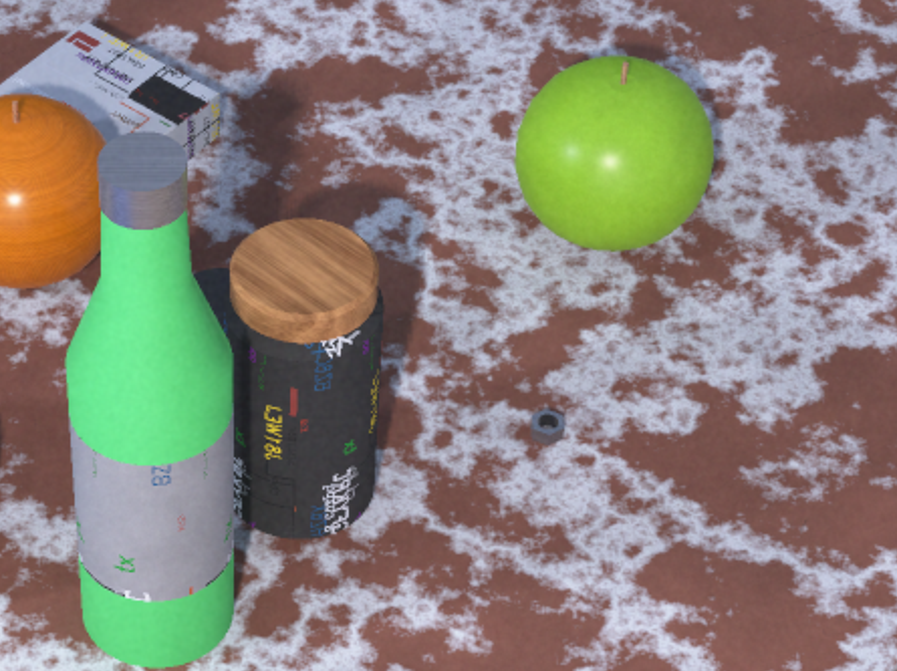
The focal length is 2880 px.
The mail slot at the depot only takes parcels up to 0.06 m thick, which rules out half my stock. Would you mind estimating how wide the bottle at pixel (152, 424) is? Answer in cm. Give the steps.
Depth ≈ 102.4 cm
Endpoints: (69, 399), (232, 399)
Apparent size = 232 - 69 = 163 px
True size = depth × apparent size / focal length = 102.4 × 163 / 2880 = 5.8 cm
